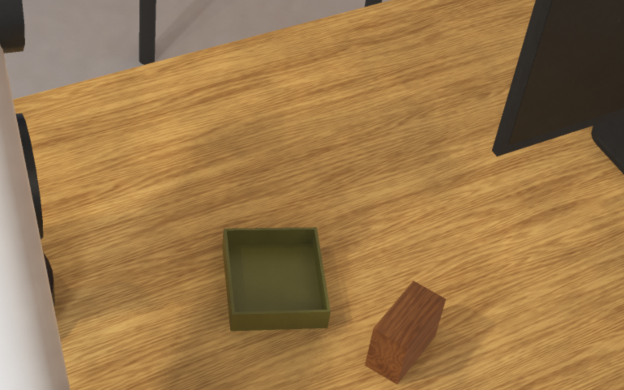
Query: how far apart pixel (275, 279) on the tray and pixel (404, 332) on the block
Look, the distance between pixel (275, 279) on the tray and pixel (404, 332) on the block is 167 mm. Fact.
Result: Straight line: 167 mm.
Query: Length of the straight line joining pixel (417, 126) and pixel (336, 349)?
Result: 350 mm
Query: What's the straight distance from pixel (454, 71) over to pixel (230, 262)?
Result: It comes to 428 mm.
